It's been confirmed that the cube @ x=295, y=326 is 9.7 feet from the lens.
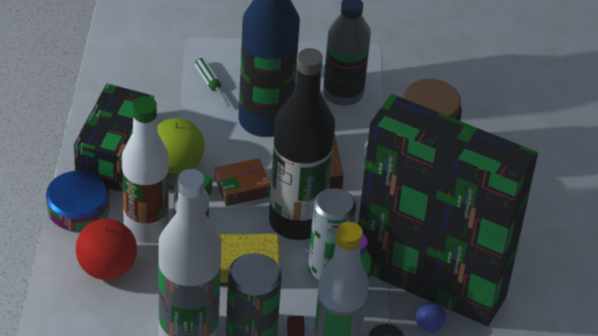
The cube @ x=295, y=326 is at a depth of 9.7 feet.
